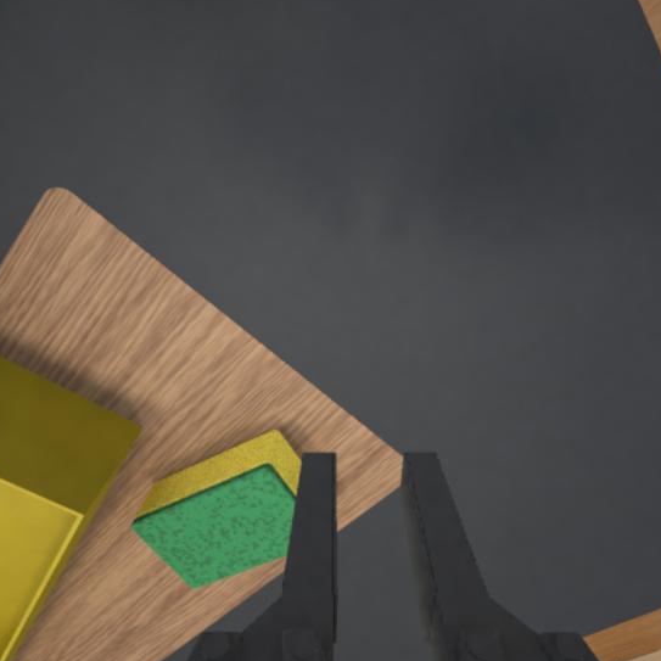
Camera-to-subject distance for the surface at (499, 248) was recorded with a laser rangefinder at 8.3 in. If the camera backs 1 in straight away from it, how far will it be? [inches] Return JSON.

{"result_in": 9.3}

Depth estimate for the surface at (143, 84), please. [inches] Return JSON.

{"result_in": 7.4}

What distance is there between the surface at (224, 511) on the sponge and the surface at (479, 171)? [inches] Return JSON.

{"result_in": 8.3}

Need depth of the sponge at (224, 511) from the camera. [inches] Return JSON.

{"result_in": 9.6}

